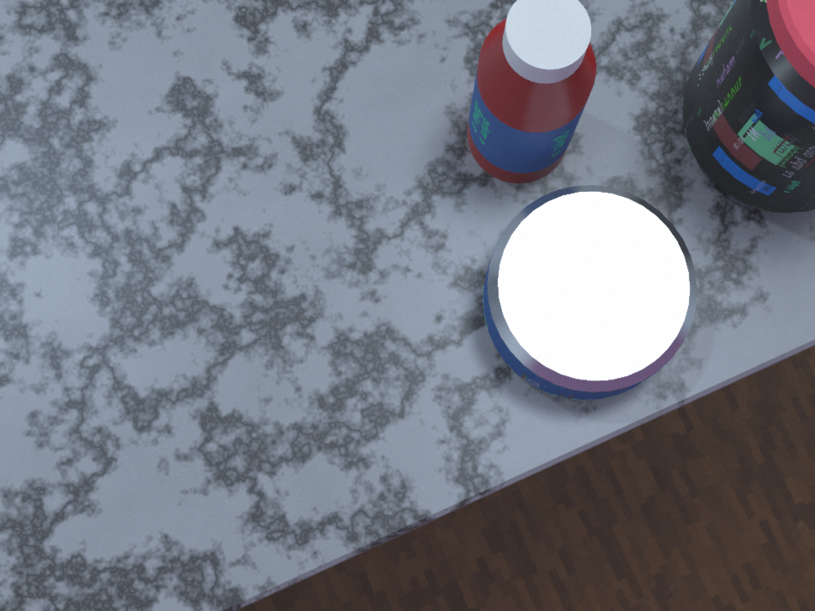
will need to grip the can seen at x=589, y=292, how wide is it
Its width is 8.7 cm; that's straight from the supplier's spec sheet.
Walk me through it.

Real size ≈ 8.7 cm (as stated)
So the width is 8.7 cm.
